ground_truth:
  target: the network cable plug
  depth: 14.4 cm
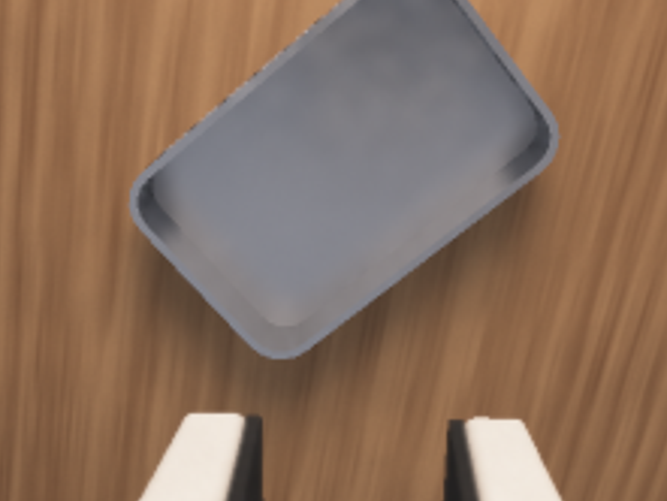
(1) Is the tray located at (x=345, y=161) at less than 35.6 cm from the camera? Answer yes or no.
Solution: yes
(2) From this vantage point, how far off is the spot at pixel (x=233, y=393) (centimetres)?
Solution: 32.7 cm.
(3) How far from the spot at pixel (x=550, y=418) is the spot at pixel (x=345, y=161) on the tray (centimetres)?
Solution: It's about 12.4 cm.
